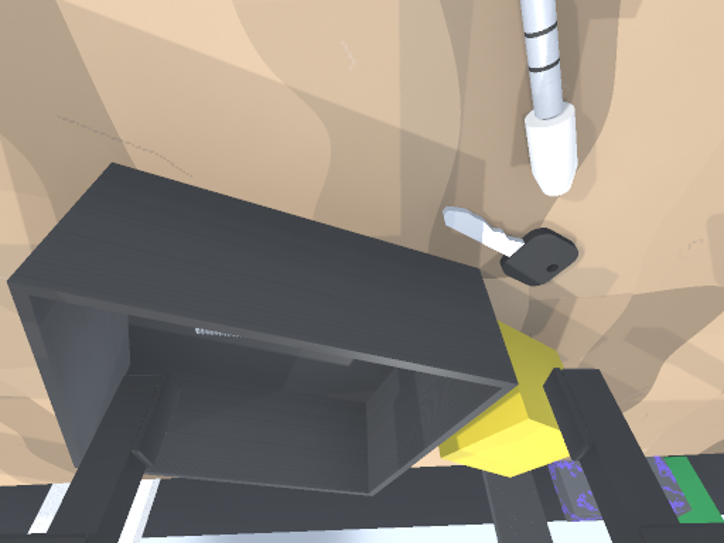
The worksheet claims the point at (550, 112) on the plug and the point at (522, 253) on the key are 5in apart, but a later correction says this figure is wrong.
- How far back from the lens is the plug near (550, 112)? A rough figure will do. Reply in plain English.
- The plug near (550, 112) sits about 4in away.
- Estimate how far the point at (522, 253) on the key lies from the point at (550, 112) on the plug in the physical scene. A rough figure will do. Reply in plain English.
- Looks like 2in.
